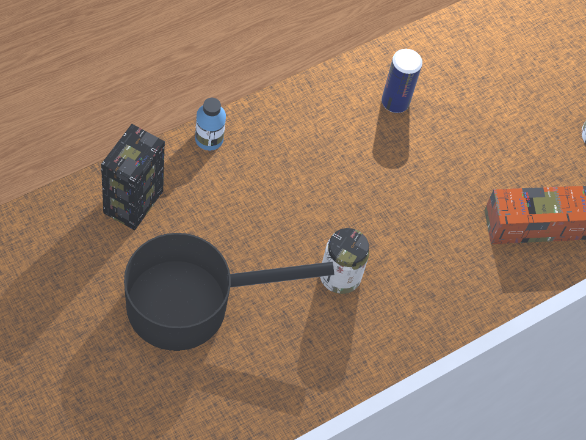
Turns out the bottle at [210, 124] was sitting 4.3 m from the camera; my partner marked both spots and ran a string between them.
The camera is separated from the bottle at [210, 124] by 4.3 m.
